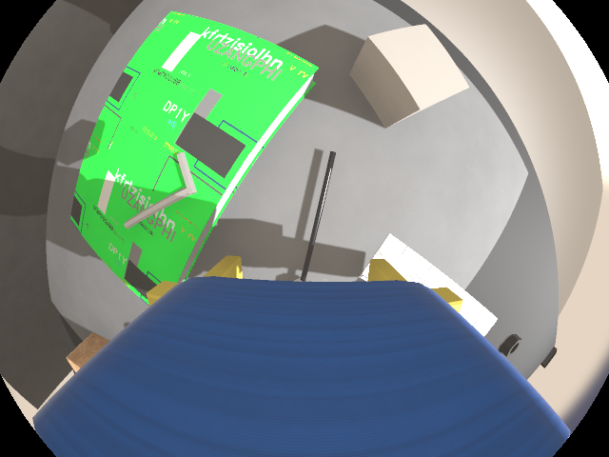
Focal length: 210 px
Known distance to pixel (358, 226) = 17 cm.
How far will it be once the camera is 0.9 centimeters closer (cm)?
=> 16.1 centimeters.
